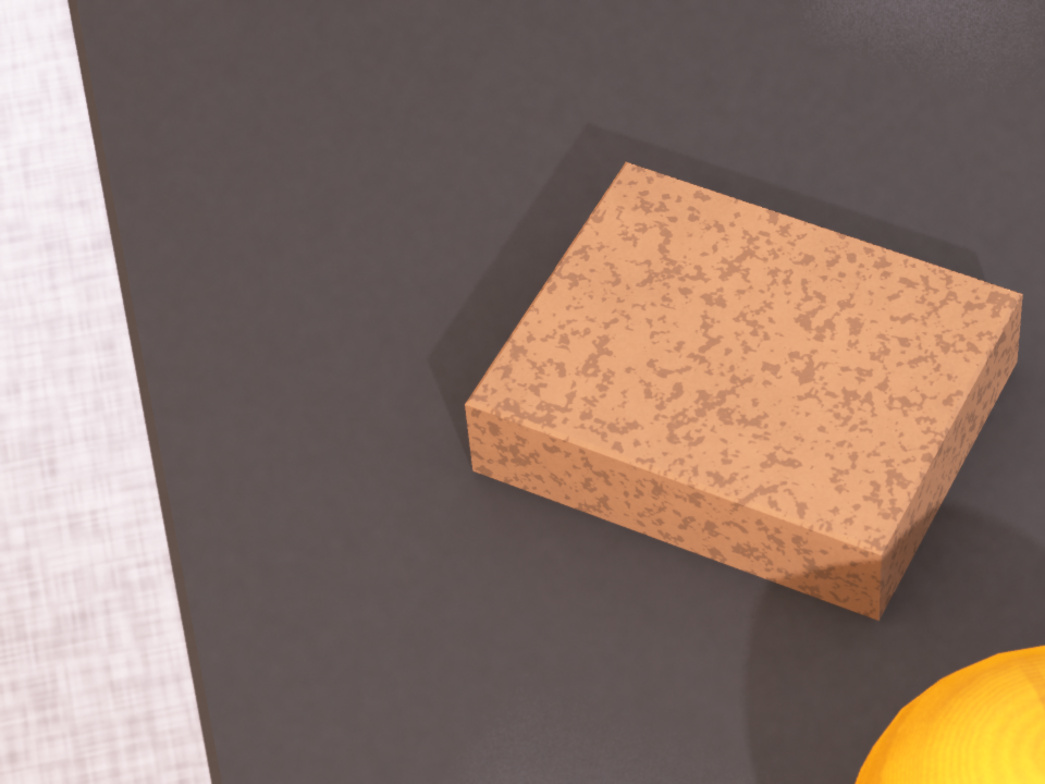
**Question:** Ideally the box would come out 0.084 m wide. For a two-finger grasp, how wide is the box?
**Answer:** Roughly 0.087 m

